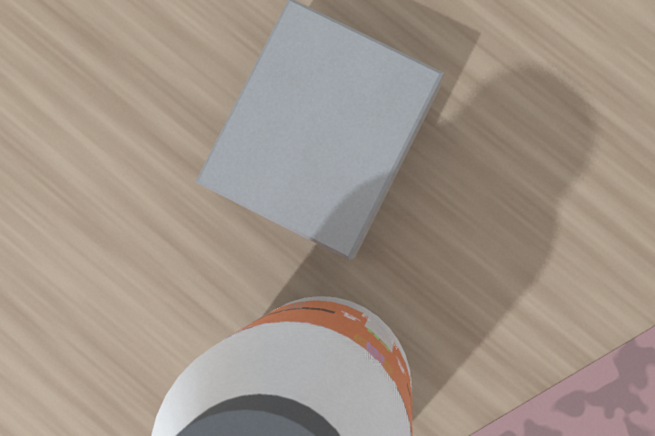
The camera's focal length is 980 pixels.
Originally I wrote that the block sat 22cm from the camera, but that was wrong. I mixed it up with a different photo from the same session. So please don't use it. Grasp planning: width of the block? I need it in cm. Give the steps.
Distance from the camera ≈ 22.5 cm
Endpoints: (241, 89), (399, 167)
Size in the image = √((399 - 241)² + (167 - 89)²) = 176 px
Physical size = distance from the camera · size in the image / focal length = 22.5 · 176 / 980 = 4.0 cm
